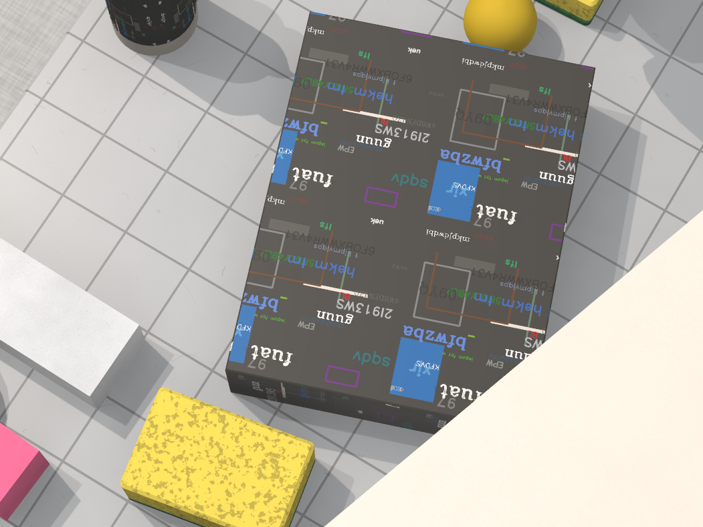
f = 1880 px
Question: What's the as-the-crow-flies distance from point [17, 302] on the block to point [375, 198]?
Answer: ~8 in.

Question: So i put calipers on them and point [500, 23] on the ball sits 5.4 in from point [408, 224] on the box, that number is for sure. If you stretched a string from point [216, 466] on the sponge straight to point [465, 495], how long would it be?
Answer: ~23.3 in.

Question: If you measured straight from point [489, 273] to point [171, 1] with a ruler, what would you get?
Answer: ~9.2 in.

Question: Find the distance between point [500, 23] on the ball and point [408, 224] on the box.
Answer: 5.4 in.

